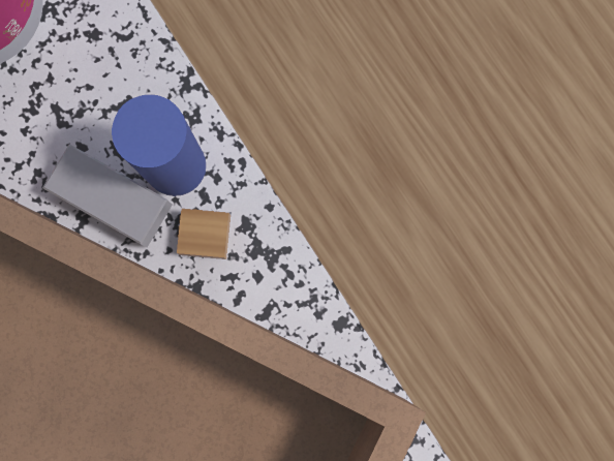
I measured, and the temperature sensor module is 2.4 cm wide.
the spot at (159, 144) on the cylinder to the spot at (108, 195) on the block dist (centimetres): 7
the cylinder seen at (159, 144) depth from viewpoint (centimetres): 38
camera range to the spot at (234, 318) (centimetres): 38
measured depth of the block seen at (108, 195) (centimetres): 44
